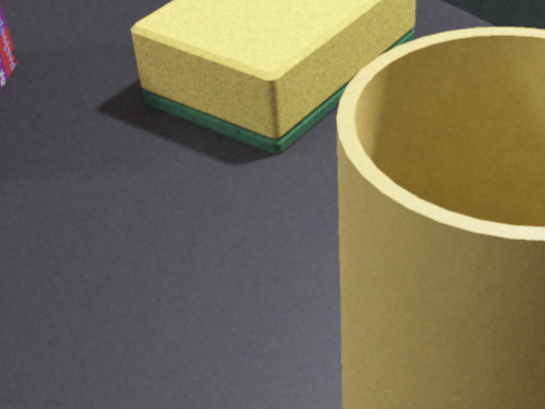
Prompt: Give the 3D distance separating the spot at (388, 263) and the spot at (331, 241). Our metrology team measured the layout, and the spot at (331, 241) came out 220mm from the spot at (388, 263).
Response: 220mm, as you mentioned.

